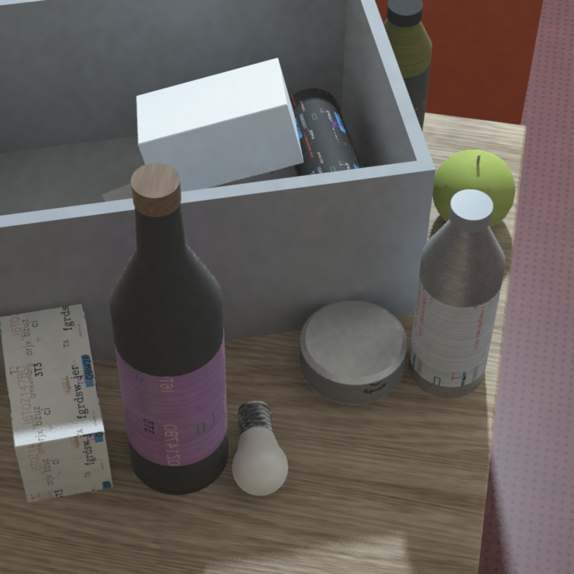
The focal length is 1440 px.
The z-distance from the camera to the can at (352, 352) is 44.6 inches.
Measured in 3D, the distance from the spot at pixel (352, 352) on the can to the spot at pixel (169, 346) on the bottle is 8.9 inches.
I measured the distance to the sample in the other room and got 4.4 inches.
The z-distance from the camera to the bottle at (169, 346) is 37.3 inches.
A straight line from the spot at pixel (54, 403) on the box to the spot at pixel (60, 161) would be 13 inches long.
